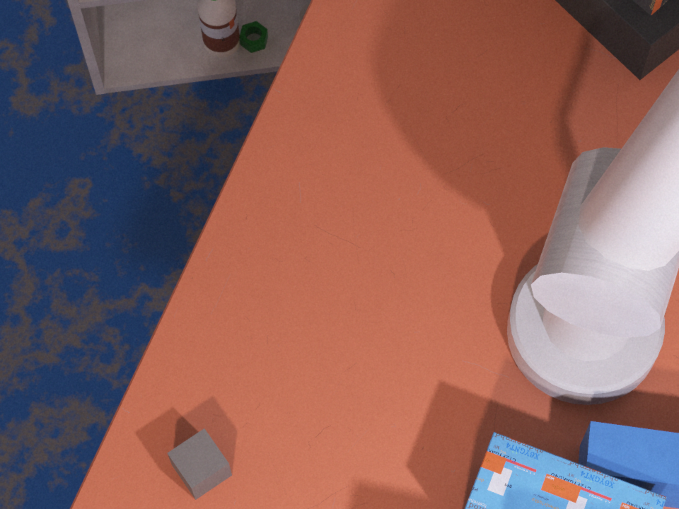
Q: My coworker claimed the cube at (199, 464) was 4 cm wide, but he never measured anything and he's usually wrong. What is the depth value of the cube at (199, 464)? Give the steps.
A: Actual size ≈ 3.5 cm
Edge pixels: (180, 476), (219, 451)
Apparent size = √((219 − 180)² + (476 − 451)²) = 46 px
Focal length ≈ 1610 px
Depth = focal length × actual size ÷ apparent size = 1610 × 3.5 ÷ 46 = 122.5 cm
